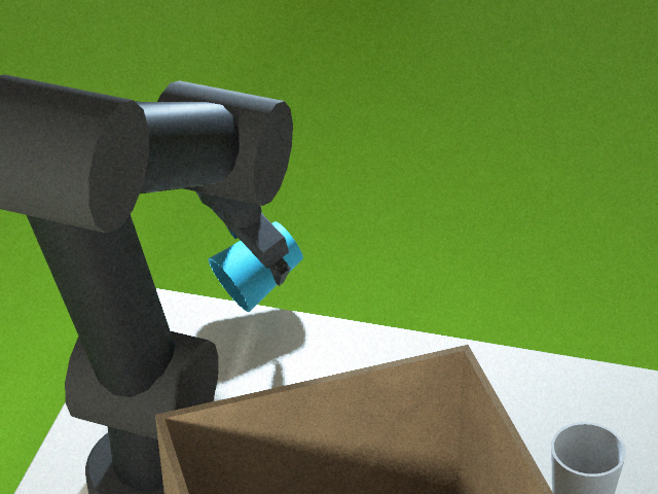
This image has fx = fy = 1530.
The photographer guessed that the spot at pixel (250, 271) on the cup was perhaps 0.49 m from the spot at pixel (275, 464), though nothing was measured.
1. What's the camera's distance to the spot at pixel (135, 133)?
1.22 m.
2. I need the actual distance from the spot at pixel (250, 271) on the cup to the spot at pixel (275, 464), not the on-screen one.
0.34 m.
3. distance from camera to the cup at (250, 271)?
1.73 m.
